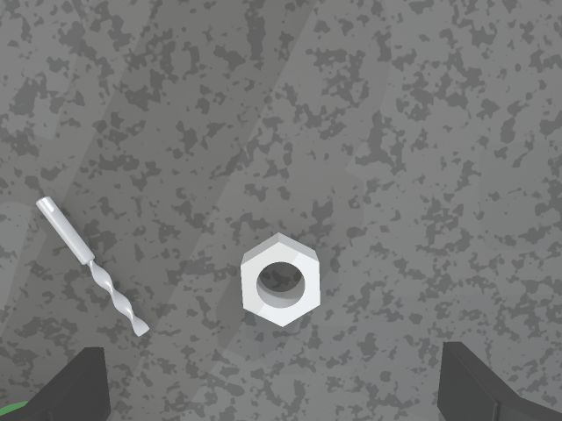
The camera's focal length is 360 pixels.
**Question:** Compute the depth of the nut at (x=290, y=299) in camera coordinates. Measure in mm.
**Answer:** 155 mm

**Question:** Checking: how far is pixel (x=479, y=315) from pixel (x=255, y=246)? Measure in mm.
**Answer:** 110 mm

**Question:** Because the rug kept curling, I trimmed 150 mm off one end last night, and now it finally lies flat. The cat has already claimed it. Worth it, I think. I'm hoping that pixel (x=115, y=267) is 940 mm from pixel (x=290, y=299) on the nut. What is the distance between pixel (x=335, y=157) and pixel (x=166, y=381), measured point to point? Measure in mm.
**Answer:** 134 mm

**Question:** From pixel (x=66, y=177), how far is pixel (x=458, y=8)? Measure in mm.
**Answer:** 180 mm

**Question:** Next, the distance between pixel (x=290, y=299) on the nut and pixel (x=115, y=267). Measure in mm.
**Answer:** 81 mm

